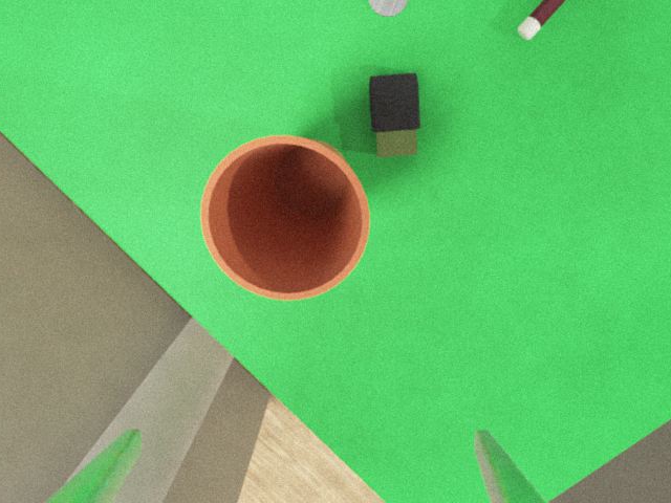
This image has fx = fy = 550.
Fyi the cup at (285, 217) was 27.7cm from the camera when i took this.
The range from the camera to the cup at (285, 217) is 27.7cm.
